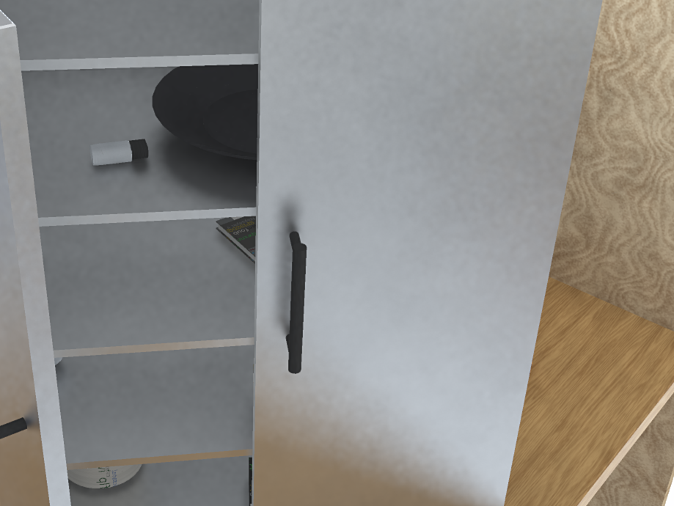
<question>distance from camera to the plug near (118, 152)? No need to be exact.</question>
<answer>about 0.98 m</answer>
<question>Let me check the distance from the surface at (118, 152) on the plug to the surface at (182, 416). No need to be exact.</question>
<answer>about 0.29 m</answer>
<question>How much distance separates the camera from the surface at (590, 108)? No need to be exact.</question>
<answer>about 1.44 m</answer>
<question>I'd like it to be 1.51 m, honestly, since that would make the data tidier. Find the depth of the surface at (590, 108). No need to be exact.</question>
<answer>about 1.44 m</answer>
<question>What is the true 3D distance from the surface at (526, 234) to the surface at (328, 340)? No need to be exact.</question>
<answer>about 0.19 m</answer>
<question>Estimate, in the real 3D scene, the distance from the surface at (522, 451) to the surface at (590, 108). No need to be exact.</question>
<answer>about 0.42 m</answer>
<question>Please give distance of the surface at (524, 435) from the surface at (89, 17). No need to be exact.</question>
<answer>about 0.7 m</answer>
